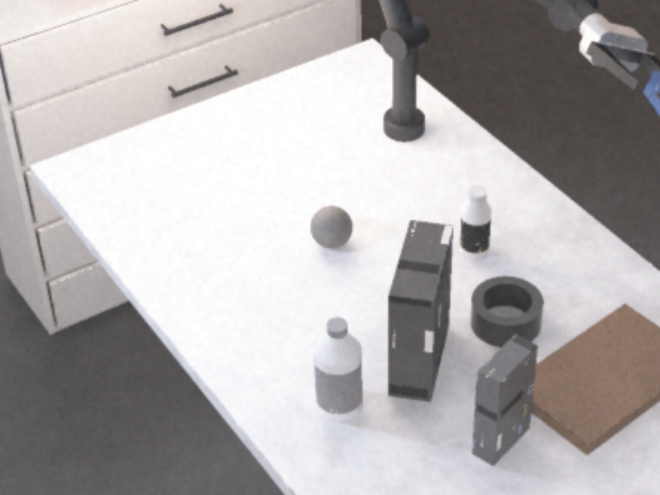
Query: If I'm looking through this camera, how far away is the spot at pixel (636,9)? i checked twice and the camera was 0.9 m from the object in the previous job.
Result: ~4.19 m
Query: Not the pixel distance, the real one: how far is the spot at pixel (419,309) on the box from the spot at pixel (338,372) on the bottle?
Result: ~0.15 m
